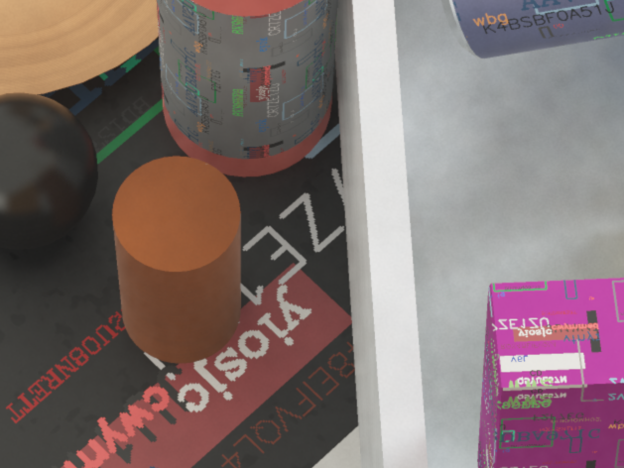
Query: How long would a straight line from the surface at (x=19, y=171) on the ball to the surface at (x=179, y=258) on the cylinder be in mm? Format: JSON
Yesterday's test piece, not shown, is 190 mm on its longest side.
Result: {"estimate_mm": 78}
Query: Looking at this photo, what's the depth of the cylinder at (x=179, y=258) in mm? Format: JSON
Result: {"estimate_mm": 957}
